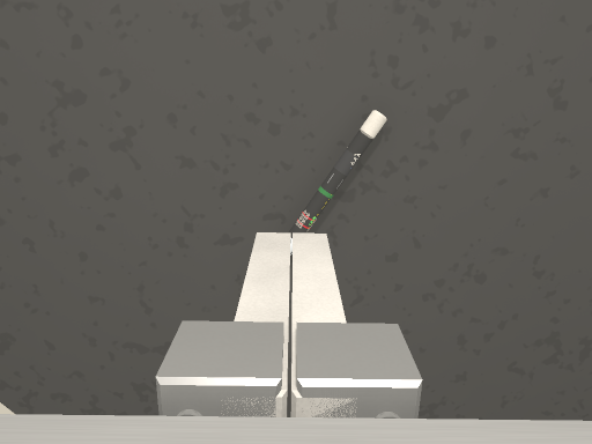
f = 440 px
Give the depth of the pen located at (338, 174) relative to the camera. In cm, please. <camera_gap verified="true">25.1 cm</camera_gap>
25.1 cm
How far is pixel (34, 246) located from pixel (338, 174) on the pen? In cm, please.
roughly 19.1 cm
